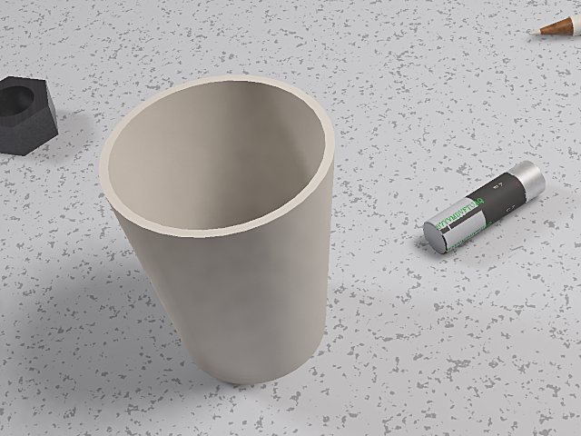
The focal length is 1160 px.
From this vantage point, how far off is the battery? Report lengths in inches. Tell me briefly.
17.1 inches.
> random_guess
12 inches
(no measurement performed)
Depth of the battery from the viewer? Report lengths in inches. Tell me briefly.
Around 17.1 inches.
